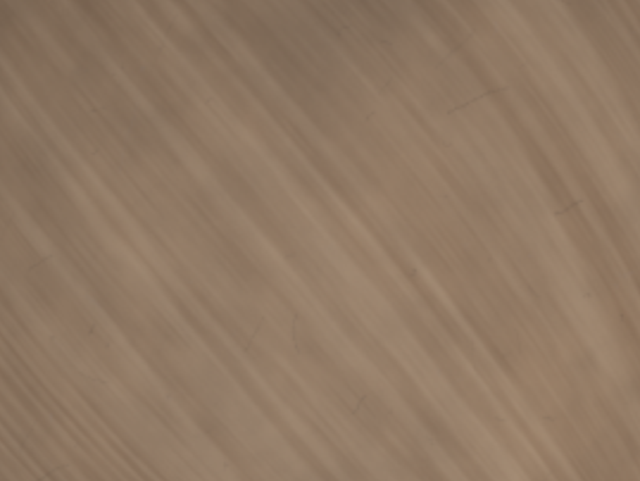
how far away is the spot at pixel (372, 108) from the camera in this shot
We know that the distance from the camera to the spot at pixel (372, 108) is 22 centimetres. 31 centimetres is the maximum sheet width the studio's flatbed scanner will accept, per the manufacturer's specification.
22 centimetres.
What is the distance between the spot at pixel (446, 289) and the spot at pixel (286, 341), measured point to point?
~7.3 centimetres.
